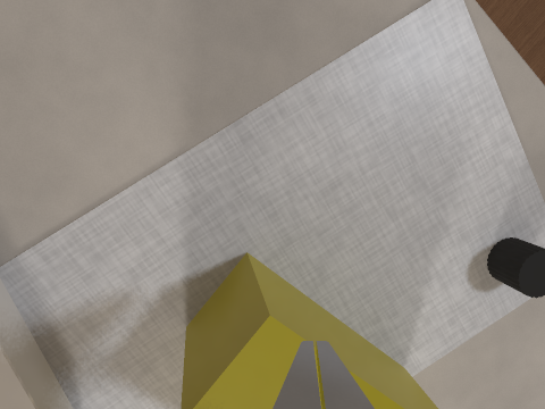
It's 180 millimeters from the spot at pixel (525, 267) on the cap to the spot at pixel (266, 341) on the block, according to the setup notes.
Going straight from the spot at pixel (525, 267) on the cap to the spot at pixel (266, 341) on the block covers 180 millimeters.
